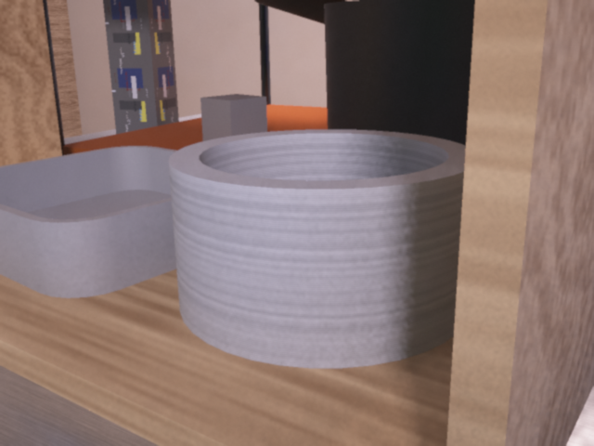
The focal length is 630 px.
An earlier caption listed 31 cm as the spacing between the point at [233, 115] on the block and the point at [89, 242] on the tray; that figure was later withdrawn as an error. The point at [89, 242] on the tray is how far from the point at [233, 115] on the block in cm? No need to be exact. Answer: approximately 25 cm
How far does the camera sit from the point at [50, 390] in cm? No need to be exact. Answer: approximately 17 cm
